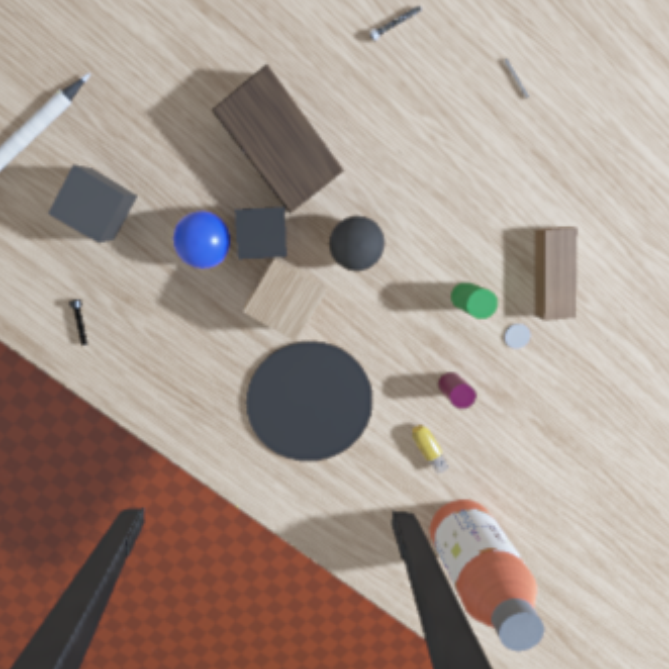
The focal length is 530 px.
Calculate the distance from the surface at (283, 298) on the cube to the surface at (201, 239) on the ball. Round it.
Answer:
7 centimetres
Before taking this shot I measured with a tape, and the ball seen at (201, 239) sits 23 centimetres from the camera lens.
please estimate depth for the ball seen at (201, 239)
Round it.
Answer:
23 centimetres
